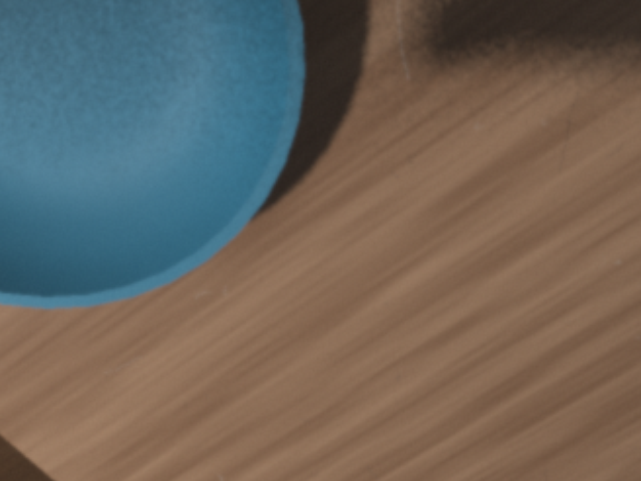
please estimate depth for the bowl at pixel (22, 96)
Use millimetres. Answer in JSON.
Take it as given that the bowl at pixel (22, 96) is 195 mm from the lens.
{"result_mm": 195}
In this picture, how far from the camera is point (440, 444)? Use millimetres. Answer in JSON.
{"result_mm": 244}
